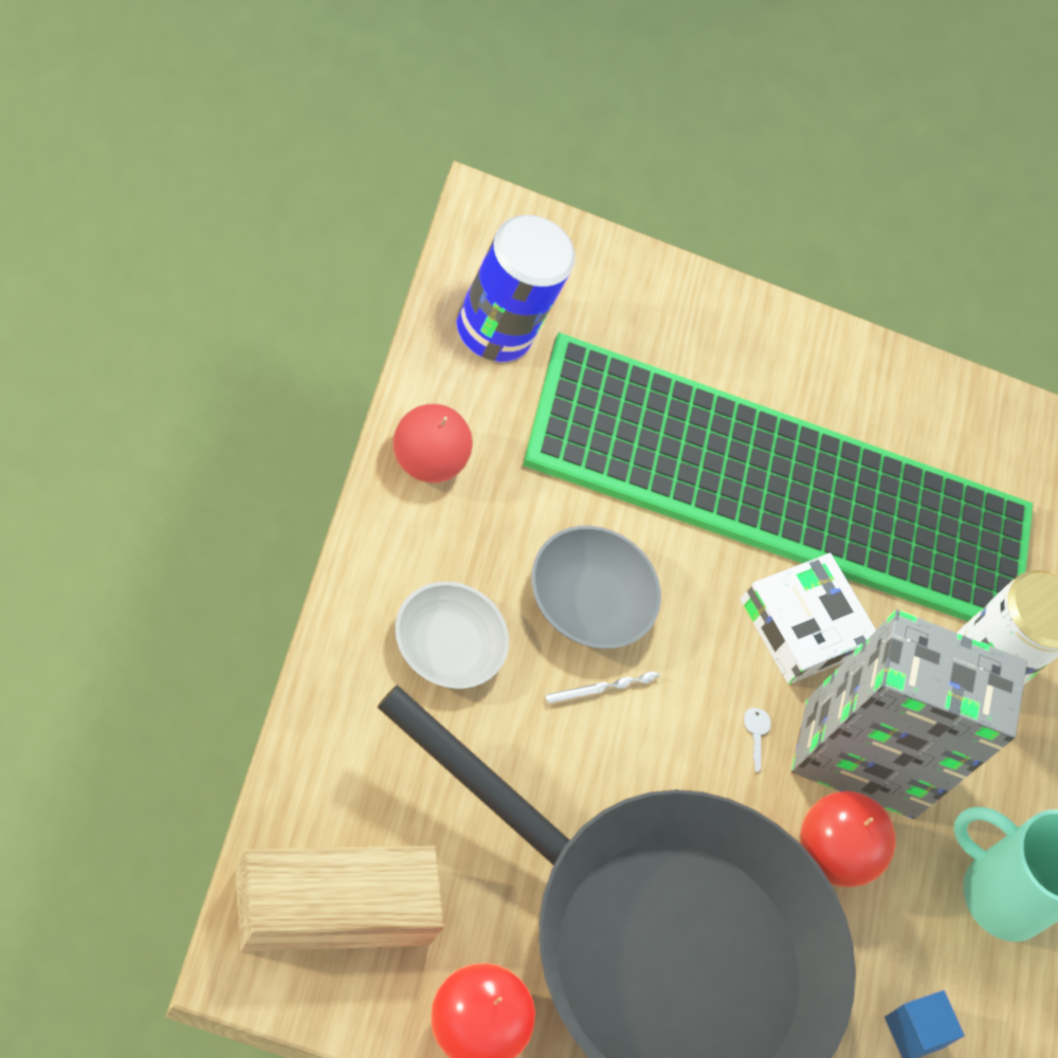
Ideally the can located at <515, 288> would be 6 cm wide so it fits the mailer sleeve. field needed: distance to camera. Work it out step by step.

Real size ≈ 6.4 cm
Edge pixels: (478, 270), (551, 307)
Size in the image = √((551 - 478)² + (307 - 270)²) = 82 px
Focal length ≈ 2230 px
Depth = focal length × real size / size in the image = 2230 × 6.4 / 82 = 174.0 cm
